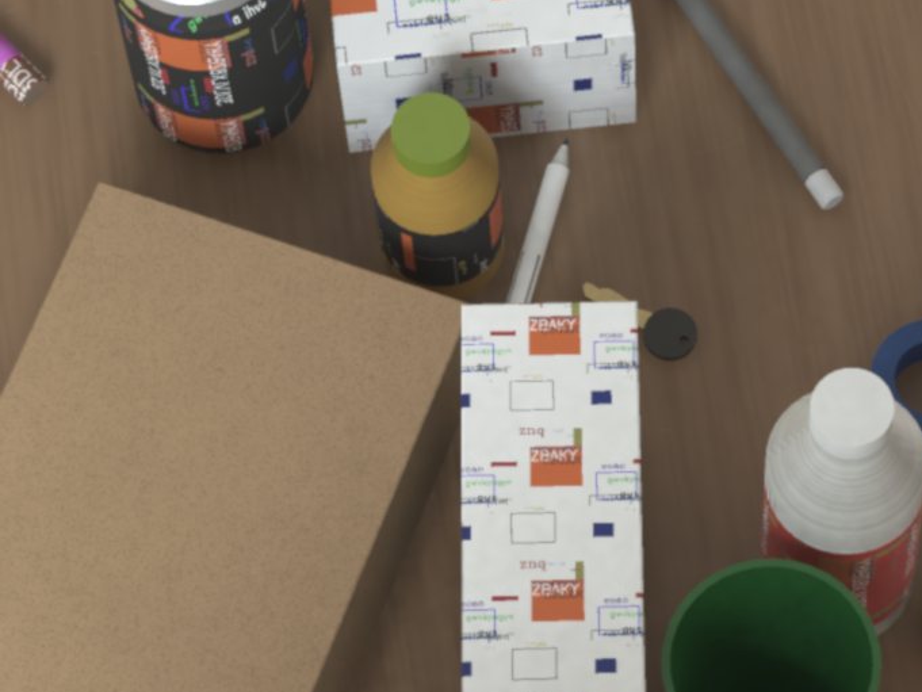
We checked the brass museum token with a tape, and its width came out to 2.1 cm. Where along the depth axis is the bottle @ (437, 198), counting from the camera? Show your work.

Real size ~ 4.8 cm
Edges: (376, 201), (500, 191)
Apparent size = sqrt((500 - 376)**2 + (201 - 191)**2) = 124 px
Focal length ~ 4640 px
Distance = focal length * real size / apparent size = 4640 * 4.8 / 124 = 179.6 cm
